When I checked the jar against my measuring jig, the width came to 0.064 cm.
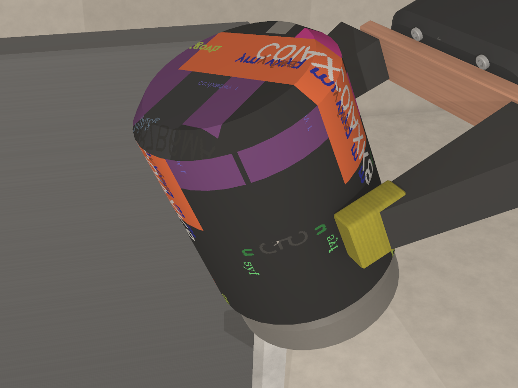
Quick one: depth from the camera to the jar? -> 0.194 metres
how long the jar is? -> 0.112 metres
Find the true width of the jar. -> 0.064 cm can't be right. It looks like about 0.064 metres.
